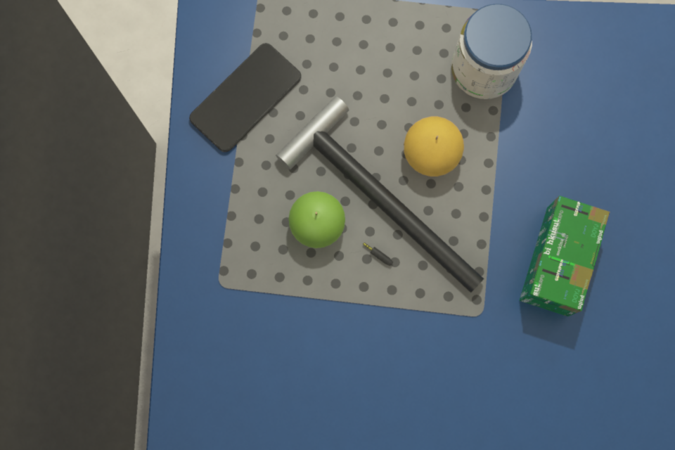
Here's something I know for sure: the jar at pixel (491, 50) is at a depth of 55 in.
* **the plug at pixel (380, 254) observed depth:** 58 in.
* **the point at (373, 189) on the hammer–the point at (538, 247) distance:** 11 in.
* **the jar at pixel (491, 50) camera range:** 55 in.
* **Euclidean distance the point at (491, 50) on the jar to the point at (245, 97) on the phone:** 16 in.
